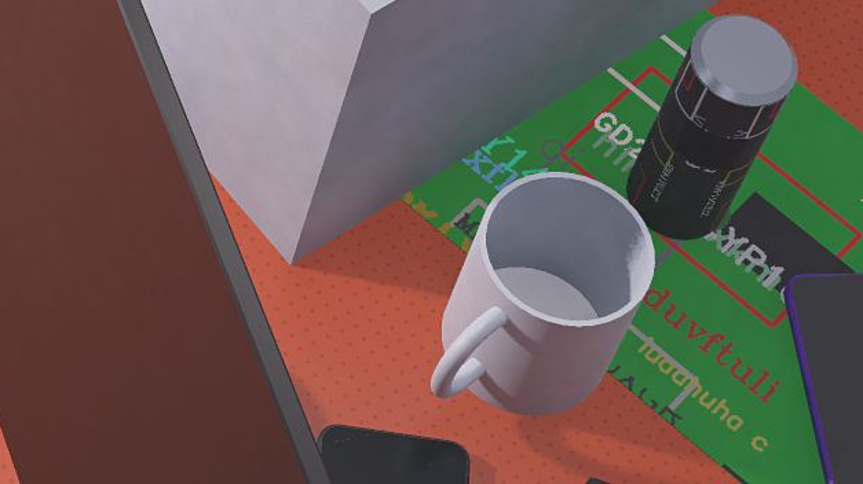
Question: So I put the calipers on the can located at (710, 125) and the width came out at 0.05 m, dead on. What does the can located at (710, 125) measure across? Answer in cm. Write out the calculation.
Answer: Real size = 5.0 cm, as given
So the width is 5.0 cm.
